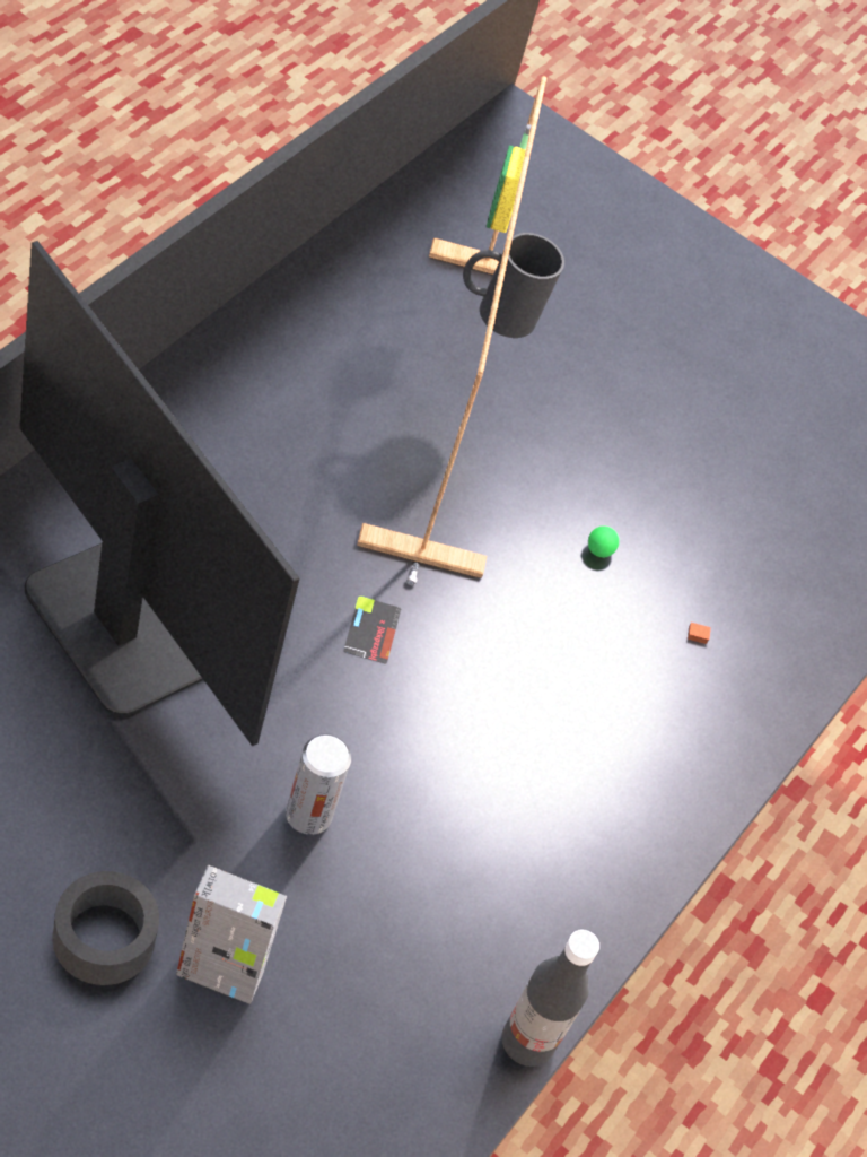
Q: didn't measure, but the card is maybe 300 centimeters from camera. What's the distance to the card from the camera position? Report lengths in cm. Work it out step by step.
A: Real span ≈ 5.1 cm
Opposite edges: (352, 624), (393, 635)
Apparent span = √((393 − 352)² + (635 − 624)²) = 42 px
Focal length ≈ 2070 px
Distance = focal length × real span / apparent span = 2070 × 5.1 / 42 = 251.4 cm
